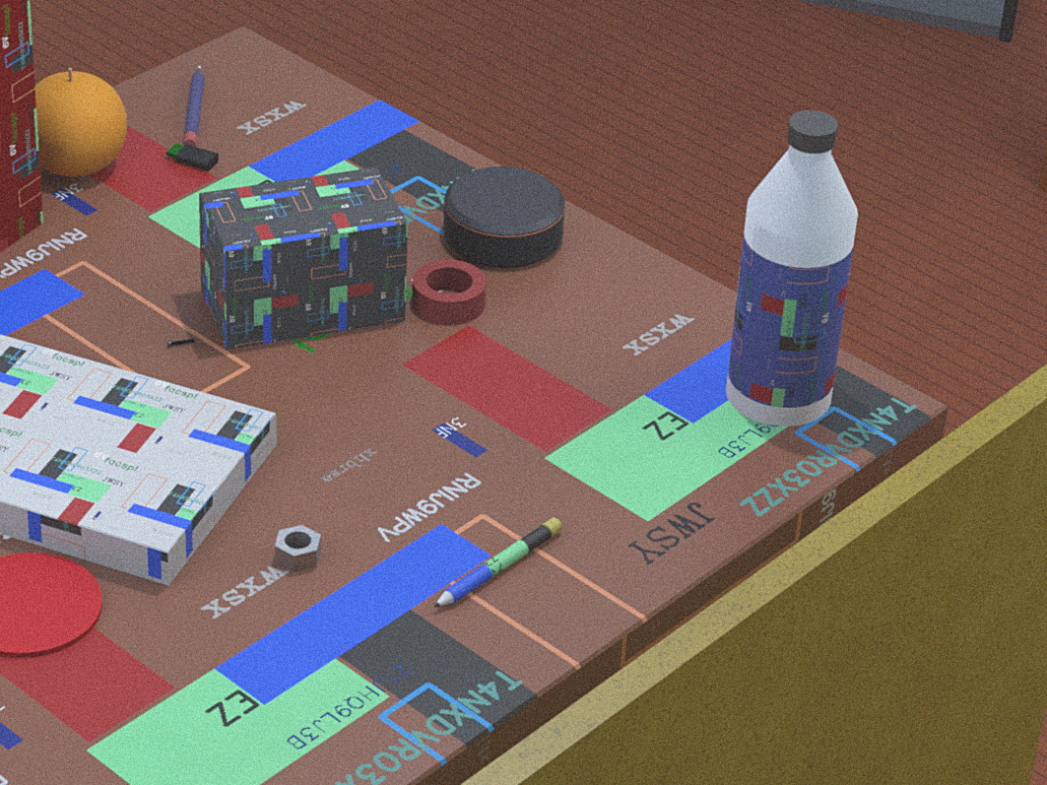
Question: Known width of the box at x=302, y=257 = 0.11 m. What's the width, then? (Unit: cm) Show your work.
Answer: True span = 11.0 cm (your figure)
So the width is 11.0 cm.
